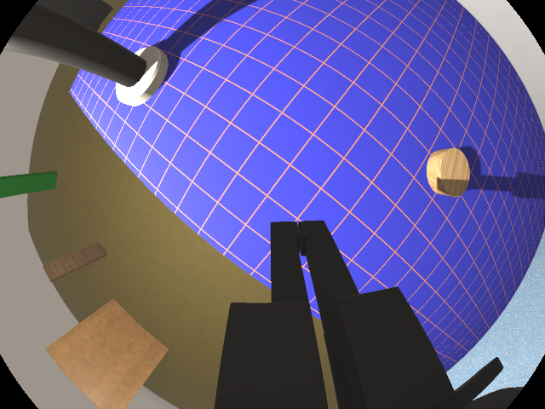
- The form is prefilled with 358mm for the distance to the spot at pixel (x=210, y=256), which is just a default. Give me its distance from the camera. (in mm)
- 1125mm.
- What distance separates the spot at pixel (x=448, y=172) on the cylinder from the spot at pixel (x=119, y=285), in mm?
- Somewhere around 2182mm.
